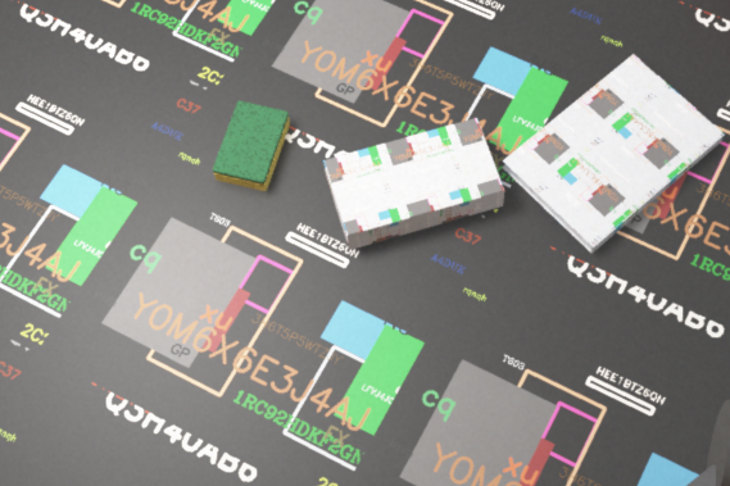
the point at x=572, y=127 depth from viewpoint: 1.38 m
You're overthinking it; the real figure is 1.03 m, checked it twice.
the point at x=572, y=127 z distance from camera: 1.03 m
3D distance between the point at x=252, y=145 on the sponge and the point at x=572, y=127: 0.26 m
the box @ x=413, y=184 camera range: 1 m
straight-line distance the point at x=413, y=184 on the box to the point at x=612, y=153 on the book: 0.17 m
